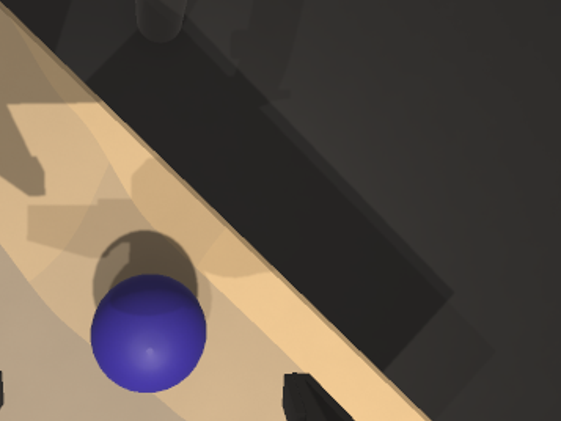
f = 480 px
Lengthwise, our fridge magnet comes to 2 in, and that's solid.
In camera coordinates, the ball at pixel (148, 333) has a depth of 6 in.
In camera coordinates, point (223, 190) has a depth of 38 in.
